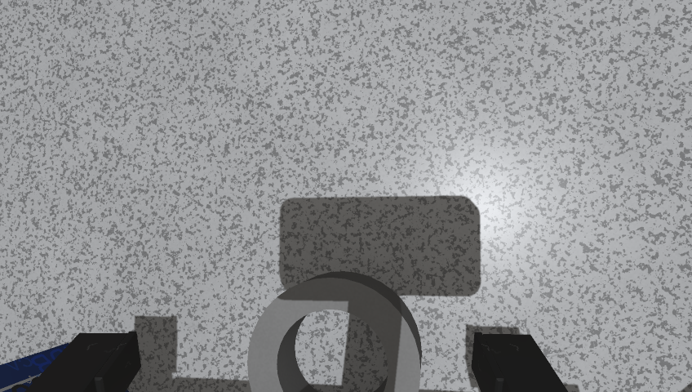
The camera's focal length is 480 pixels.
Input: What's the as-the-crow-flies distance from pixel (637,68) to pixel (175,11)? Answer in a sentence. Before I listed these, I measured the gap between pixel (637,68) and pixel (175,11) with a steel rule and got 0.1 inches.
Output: 0.1 inches can't be right. It looks like about 6 inches.
